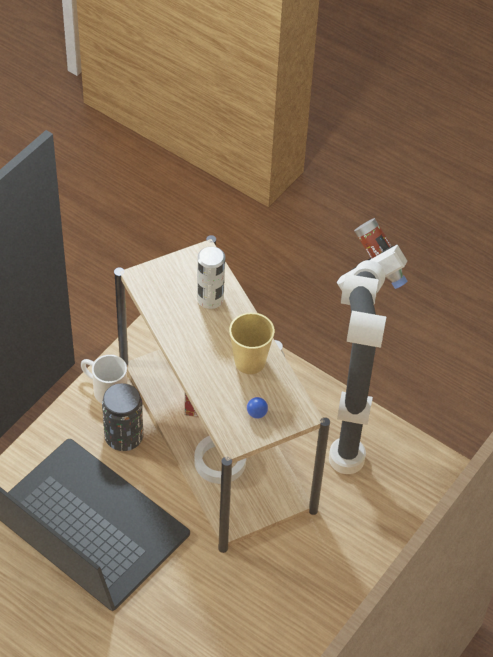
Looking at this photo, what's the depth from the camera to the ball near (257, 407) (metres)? 2.82 m
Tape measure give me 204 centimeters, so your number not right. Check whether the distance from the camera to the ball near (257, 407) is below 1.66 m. No
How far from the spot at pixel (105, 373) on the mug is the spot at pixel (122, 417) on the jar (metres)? 0.15 m
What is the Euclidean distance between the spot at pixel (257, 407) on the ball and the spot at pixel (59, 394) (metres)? 0.94 m
